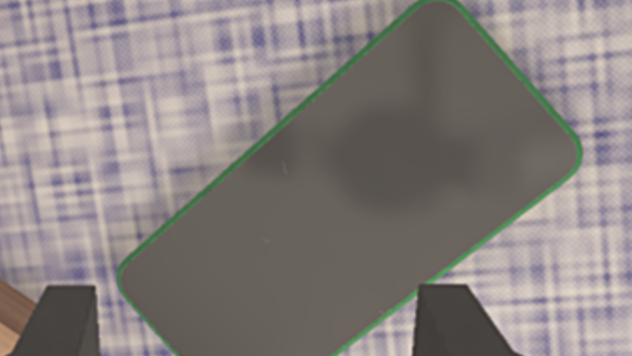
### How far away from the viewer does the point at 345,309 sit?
27.7 centimeters.

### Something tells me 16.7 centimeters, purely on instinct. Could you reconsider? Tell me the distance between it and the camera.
27.7 centimeters.

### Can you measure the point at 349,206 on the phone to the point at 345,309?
3.3 centimeters.

